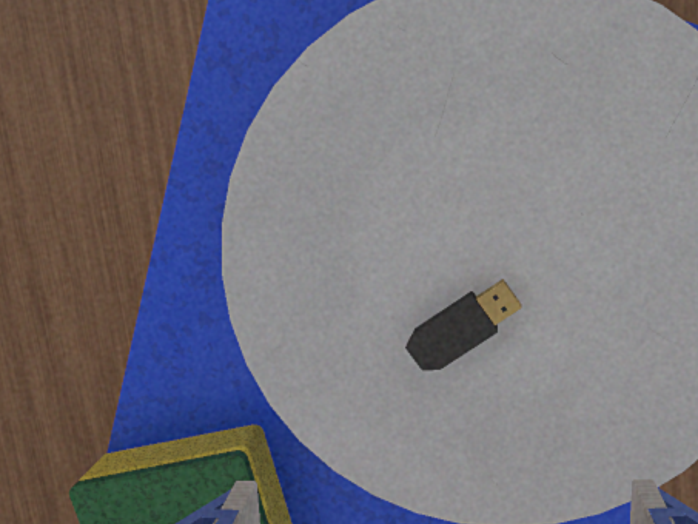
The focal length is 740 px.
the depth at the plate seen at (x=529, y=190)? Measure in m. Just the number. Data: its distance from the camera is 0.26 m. 0.26
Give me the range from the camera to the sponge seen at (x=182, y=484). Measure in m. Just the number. 0.285
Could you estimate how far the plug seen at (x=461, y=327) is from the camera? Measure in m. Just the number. 0.269
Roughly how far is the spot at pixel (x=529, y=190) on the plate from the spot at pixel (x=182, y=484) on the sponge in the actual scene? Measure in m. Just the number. 0.166
